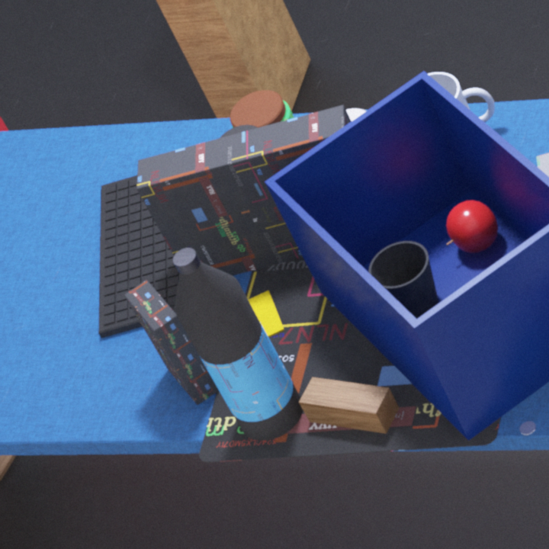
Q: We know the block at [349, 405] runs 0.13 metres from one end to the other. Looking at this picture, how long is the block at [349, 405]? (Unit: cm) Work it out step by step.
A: True size = 13.0 cm, as given
So the length is 13.0 cm.
